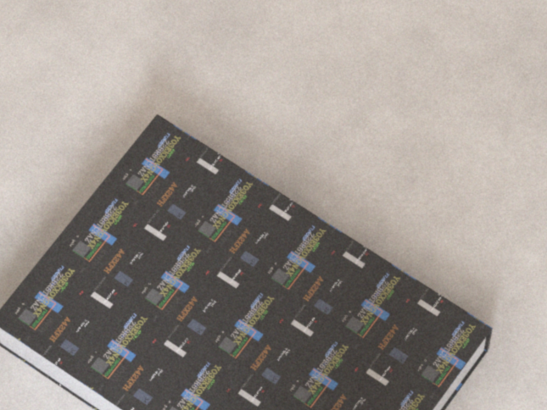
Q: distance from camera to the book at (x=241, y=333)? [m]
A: Looks like 1.58 meters.
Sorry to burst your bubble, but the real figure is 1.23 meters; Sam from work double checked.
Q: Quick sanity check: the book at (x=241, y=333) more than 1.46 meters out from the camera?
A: no
